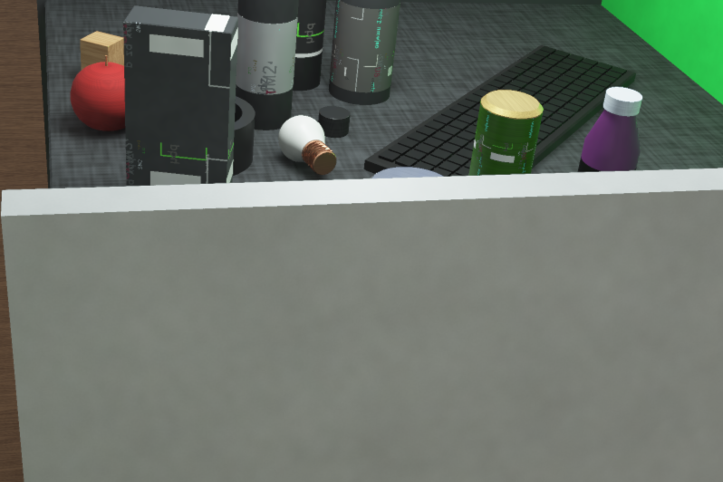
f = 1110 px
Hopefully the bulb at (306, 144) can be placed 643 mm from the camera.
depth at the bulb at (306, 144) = 1059 mm.
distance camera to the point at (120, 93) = 1078 mm.
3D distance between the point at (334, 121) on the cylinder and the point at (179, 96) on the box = 241 mm.
